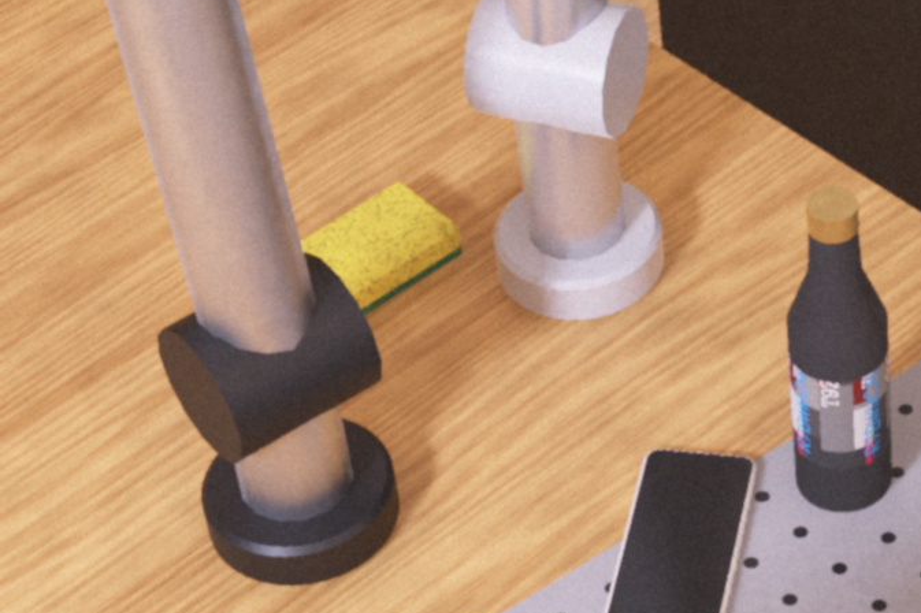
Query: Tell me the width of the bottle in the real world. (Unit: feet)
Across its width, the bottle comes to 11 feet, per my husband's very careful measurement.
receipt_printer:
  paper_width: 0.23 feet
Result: That 11 feet doesn't fit this picture. I'd estimate 0.2 feet.
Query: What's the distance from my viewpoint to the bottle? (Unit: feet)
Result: 6.4 feet.
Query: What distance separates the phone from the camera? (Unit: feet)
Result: 6.6 feet.
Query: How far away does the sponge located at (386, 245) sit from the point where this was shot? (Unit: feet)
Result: 7.2 feet.
